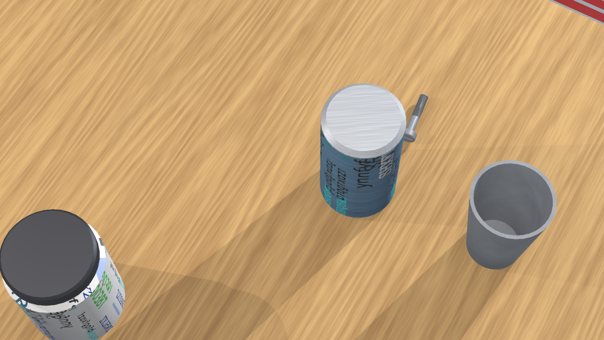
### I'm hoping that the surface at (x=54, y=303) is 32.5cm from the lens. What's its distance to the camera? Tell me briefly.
72.3cm.

